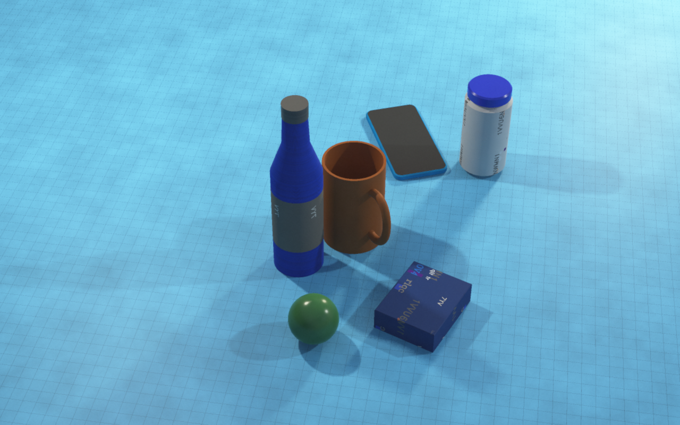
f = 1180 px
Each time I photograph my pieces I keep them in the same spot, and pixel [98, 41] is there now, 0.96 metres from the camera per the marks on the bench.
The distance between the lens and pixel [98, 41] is 0.96 metres.
